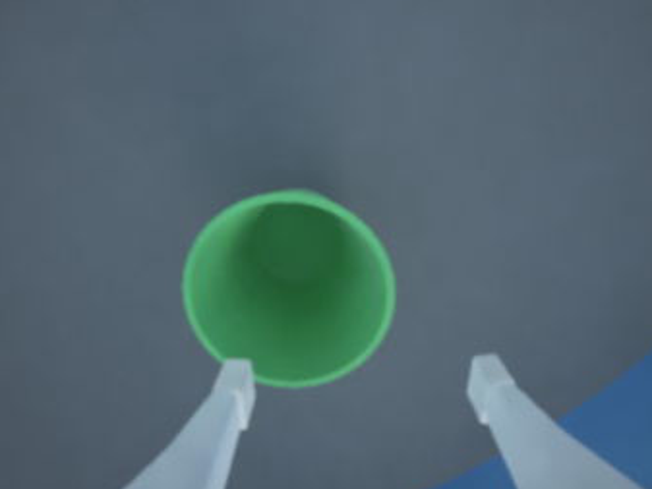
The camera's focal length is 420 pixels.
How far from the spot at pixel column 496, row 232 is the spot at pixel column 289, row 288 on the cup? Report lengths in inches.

5.1 in

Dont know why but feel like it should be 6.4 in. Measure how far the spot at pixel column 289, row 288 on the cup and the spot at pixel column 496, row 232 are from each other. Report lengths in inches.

5.1 in

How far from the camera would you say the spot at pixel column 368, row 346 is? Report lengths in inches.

6.5 in

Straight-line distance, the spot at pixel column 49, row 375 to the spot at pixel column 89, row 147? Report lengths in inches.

7.2 in

